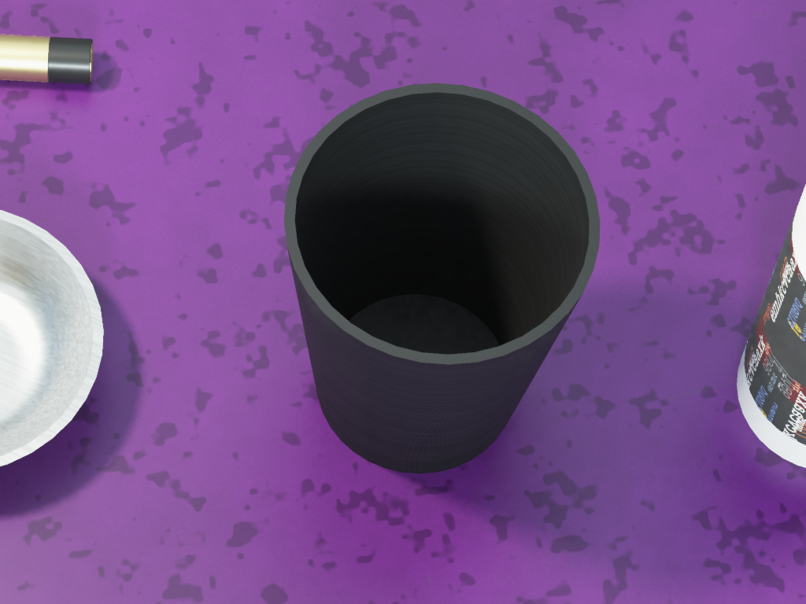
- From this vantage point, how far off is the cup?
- 0.987 m
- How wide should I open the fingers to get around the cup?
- 0.084 m
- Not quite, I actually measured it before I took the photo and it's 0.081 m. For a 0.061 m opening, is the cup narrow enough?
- No
